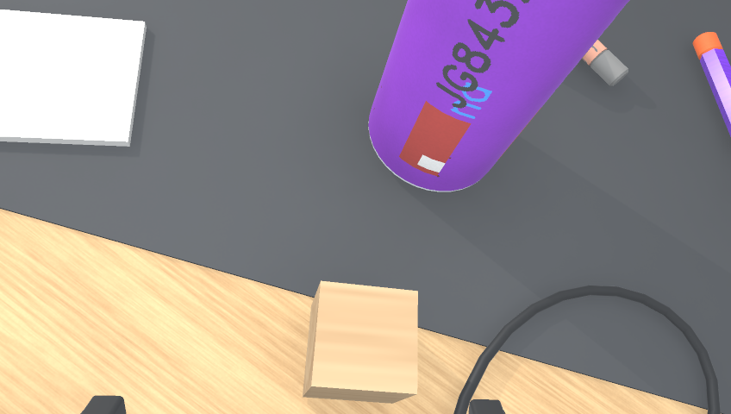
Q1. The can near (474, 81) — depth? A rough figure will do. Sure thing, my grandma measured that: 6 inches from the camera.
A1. 6 inches

